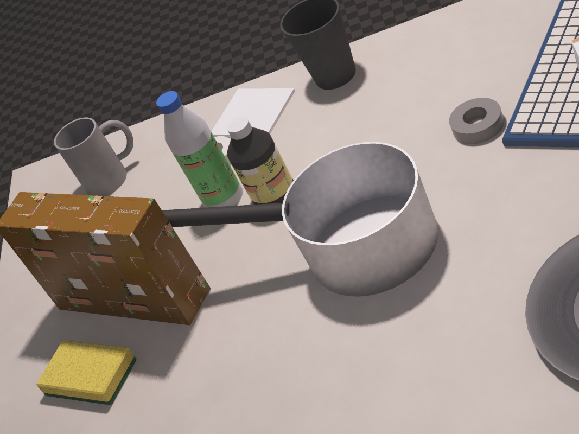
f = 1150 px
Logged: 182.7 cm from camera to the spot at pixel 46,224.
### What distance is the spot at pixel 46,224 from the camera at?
182.7 cm

